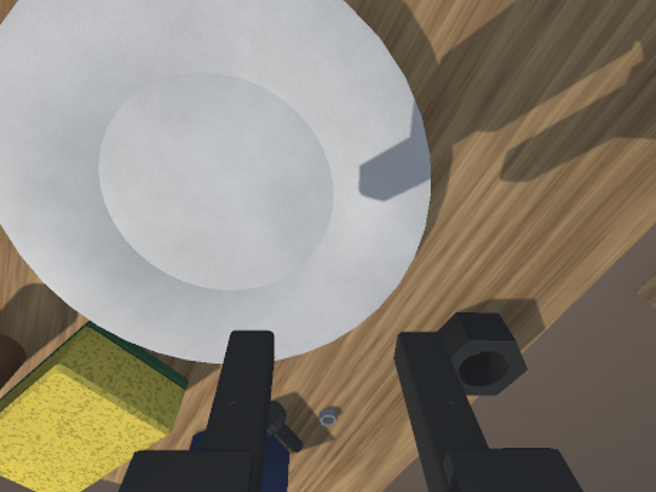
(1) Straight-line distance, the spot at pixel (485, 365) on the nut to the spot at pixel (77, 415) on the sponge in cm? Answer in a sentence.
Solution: The vector from the spot at pixel (485, 365) on the nut to the spot at pixel (77, 415) on the sponge has a length of 20.7cm.
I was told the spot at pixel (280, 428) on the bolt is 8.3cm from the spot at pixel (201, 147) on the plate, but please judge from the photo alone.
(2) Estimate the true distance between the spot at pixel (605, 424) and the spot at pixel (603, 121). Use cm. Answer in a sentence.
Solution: A string stretched from the spot at pixel (605, 424) to the spot at pixel (603, 121) would measure 196.1cm.
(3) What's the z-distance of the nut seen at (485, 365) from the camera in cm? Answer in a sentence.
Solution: The nut seen at (485, 365) is at a depth of 20.9cm.
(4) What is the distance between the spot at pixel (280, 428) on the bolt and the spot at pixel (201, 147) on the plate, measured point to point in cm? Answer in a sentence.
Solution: The Euclidean distance from the spot at pixel (280, 428) on the bolt to the spot at pixel (201, 147) on the plate measures 16cm.
